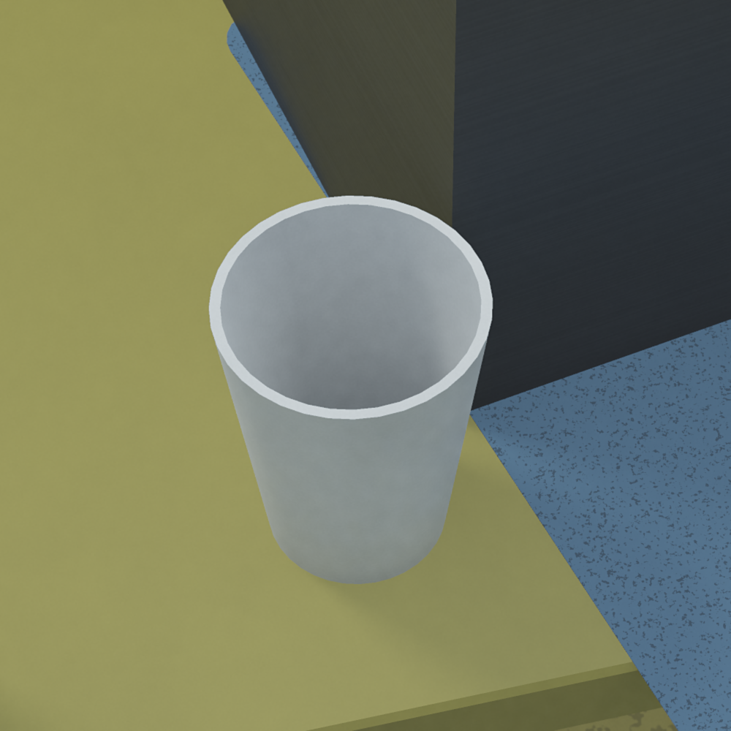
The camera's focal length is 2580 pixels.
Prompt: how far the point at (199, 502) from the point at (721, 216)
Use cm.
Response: About 17.8 cm

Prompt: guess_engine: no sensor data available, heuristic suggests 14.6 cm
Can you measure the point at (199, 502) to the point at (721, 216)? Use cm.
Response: About 17.8 cm

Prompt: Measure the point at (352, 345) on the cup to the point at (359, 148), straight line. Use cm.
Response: About 6.9 cm

